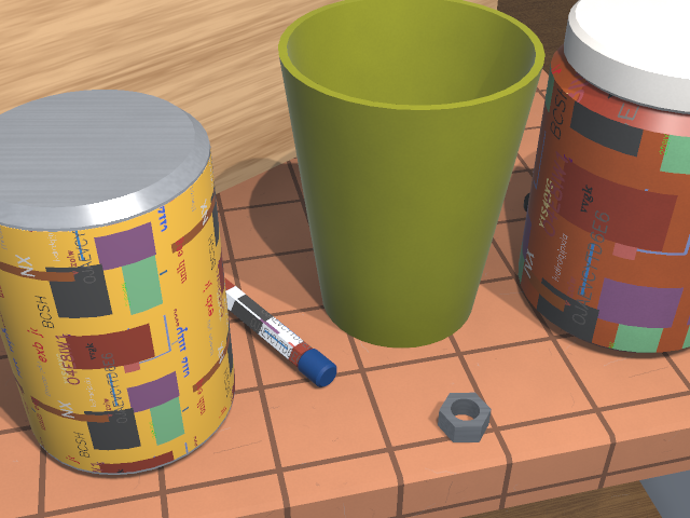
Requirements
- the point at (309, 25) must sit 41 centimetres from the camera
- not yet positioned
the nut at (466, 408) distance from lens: 31.8 centimetres
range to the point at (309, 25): 32.2 centimetres
